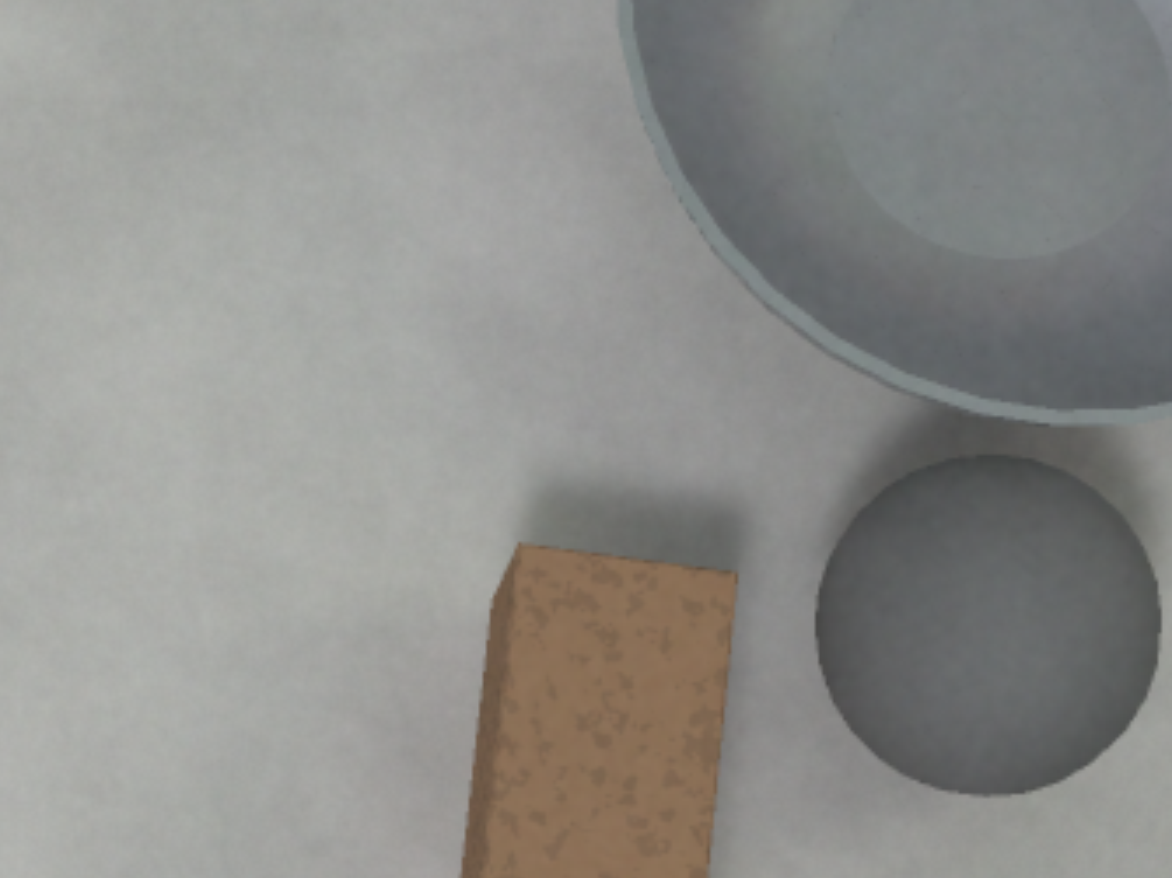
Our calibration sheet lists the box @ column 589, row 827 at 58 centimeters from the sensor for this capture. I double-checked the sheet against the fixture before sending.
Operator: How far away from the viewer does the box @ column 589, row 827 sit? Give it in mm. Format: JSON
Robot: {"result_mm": 580}
